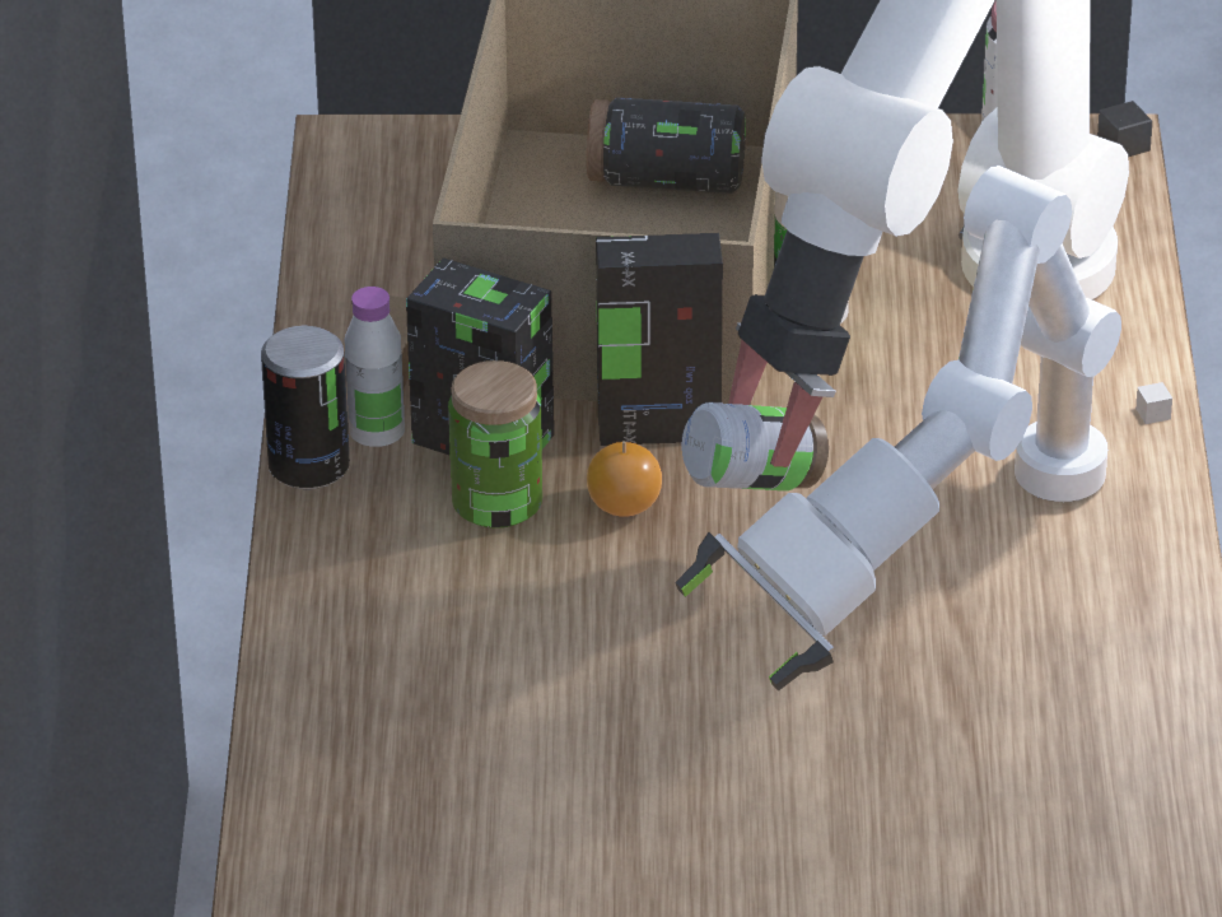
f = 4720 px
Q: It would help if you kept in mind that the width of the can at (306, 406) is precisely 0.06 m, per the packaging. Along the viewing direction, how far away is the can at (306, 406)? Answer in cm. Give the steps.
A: Real size = 6.0 cm, as given
Edge pixels: (265, 409), (346, 405)
Size in the image = sqrt((346 - 265)^2 + (409 - 405)^2) = 81 px
Distance = focal length * real size / size in the image = 4720 * 6.0 / 81 = 349.6 cm
